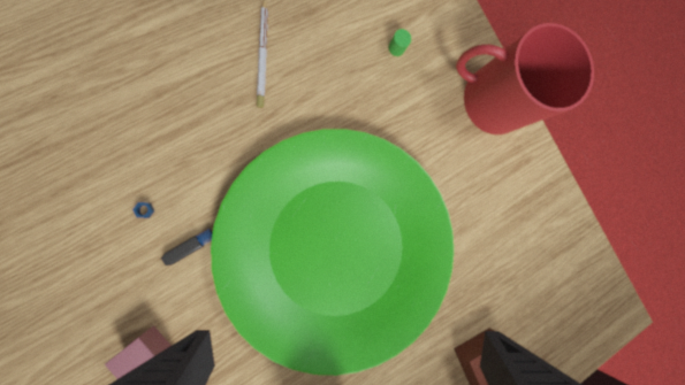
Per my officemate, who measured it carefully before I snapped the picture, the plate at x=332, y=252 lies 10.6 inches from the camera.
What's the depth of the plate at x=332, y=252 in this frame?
10.6 inches.

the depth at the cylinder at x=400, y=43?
10.8 inches.

